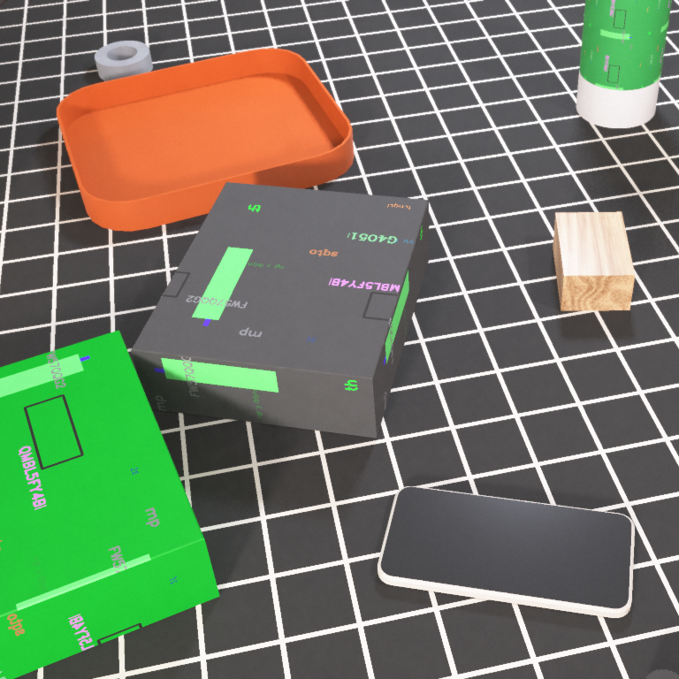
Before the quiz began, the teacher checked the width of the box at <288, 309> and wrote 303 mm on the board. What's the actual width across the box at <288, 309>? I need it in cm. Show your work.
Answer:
True span = 30.3 cm (from the question)
There's nothing to calculate: the width is 30.3 cm.
